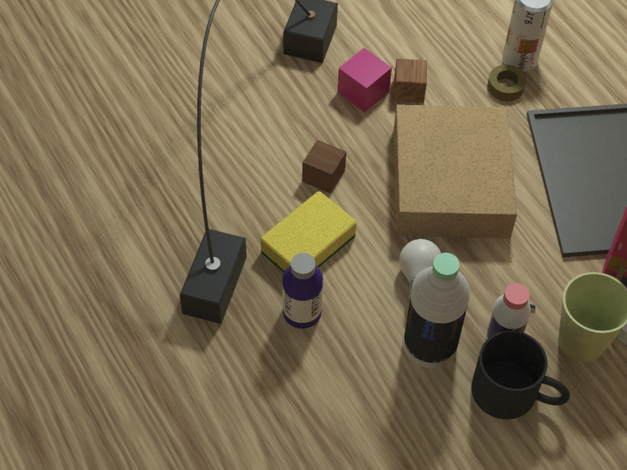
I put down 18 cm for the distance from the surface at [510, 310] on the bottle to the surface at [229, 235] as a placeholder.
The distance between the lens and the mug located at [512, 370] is 155 cm.
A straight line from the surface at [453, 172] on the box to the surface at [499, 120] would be 11 cm long.
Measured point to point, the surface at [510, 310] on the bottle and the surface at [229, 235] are 38 cm apart.
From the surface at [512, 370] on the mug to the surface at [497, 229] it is 20 cm.
